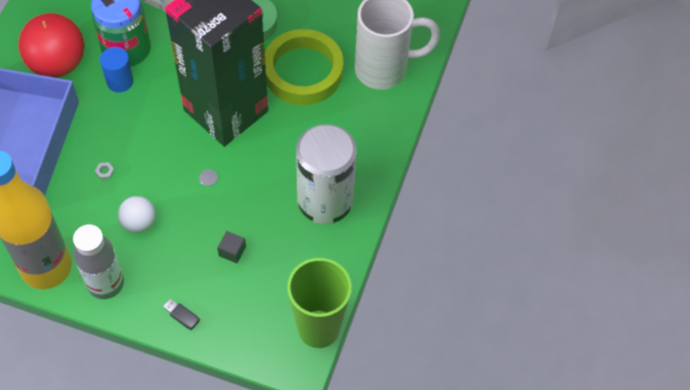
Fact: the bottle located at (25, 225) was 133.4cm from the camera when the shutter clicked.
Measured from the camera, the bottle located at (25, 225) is 133.4cm away.
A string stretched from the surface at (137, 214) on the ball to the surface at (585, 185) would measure 147.9cm.
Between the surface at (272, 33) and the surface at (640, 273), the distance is 126.5cm.
